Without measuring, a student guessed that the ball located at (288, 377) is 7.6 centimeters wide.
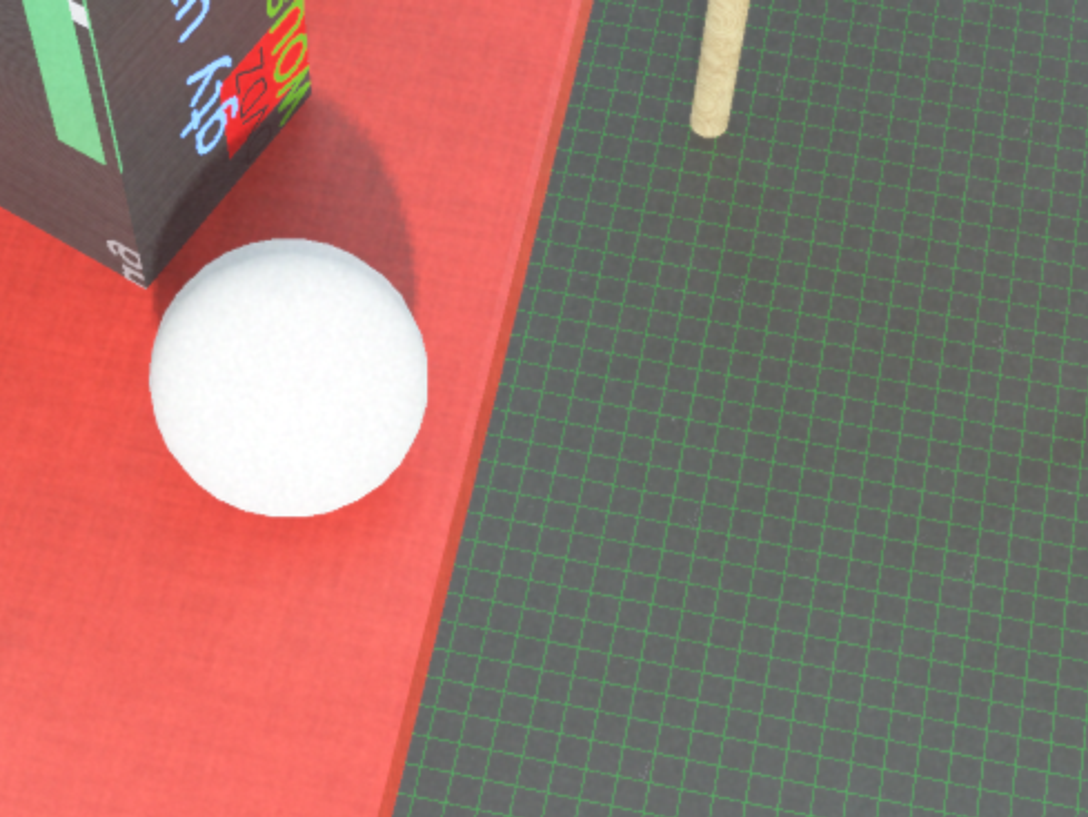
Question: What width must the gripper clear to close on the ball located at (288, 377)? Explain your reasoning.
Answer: Distance from the camera ≈ 44.5 cm
Edges: (150, 377), (426, 377)
Span in pixels = 426 − 150 = 276 px
Focal length ≈ 2230 px
True span = distance from the camera × span in pixels / focal length = 44.5 × 276 / 2230 = 5.5 cm
